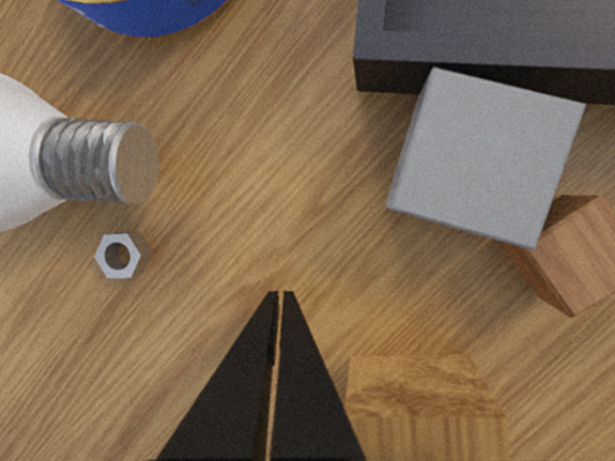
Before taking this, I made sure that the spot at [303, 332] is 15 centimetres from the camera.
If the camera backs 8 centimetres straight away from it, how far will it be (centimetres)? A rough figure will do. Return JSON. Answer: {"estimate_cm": 23}
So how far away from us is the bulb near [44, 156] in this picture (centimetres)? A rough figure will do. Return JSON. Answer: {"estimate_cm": 16}
